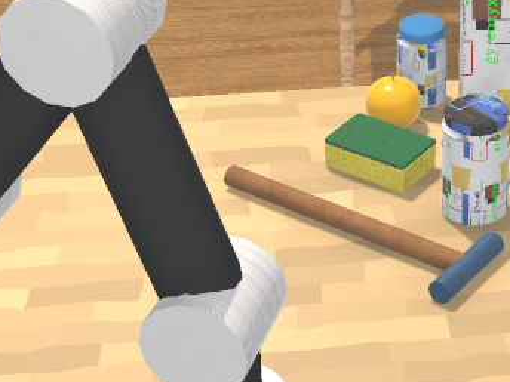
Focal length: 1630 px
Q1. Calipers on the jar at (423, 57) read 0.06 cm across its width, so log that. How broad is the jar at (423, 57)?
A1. Roughly 0.06 m. The 0.06 cm figure must have the wrong number or unit.

